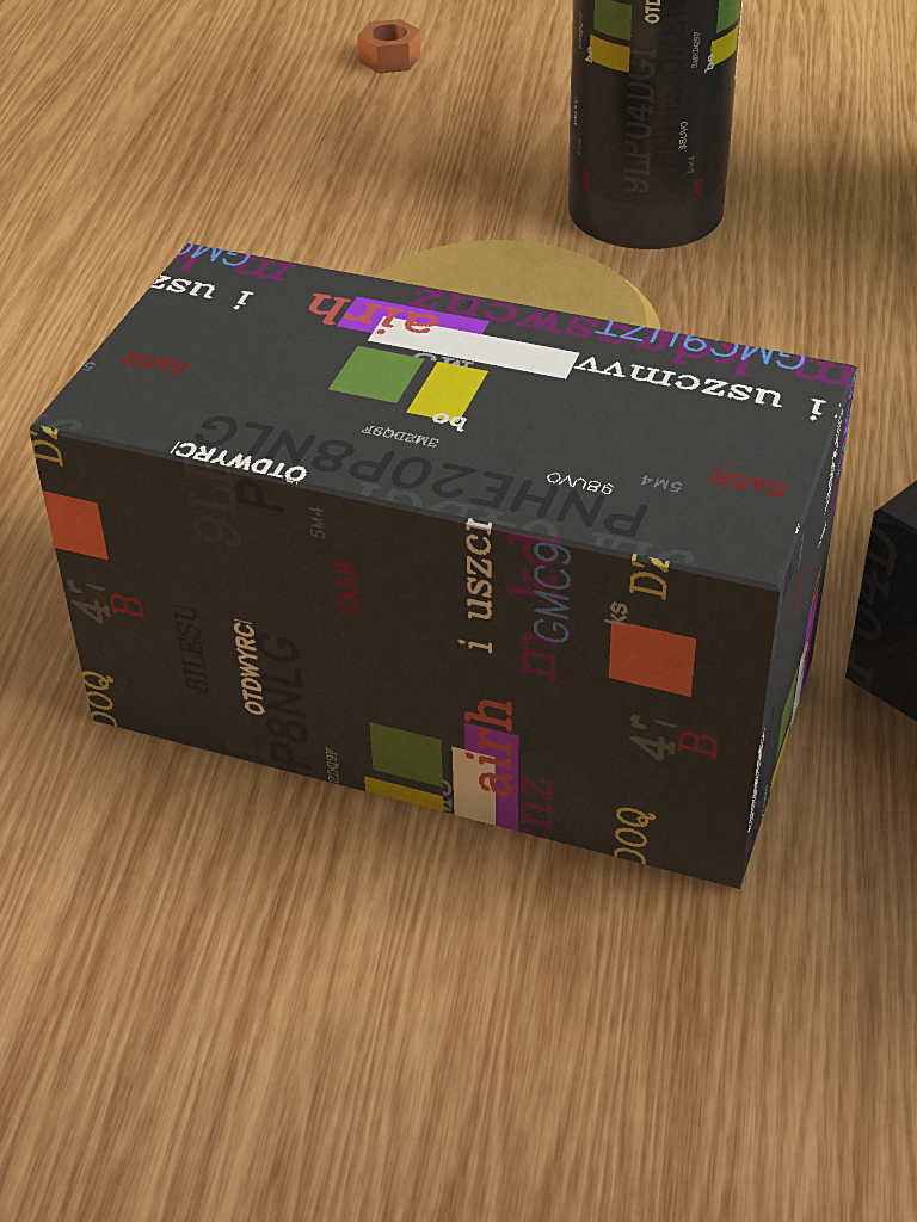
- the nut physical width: 0.021 meters
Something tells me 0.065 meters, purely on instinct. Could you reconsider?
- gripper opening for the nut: 0.021 meters
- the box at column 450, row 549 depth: 0.348 meters
